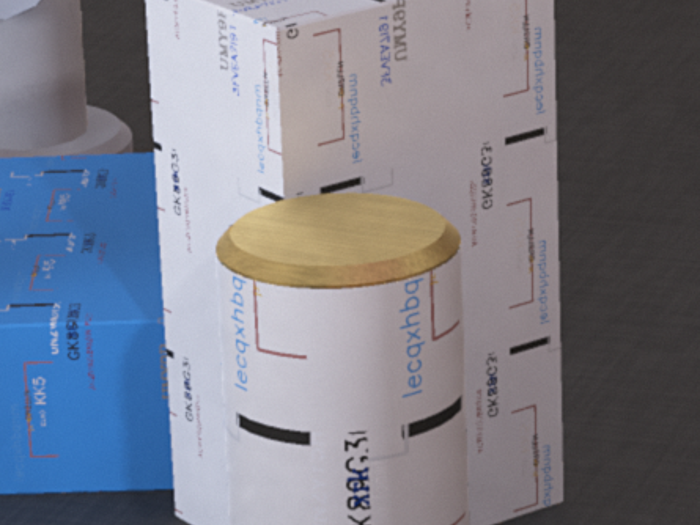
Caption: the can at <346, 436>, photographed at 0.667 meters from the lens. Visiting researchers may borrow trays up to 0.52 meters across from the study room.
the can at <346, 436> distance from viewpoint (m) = 0.667
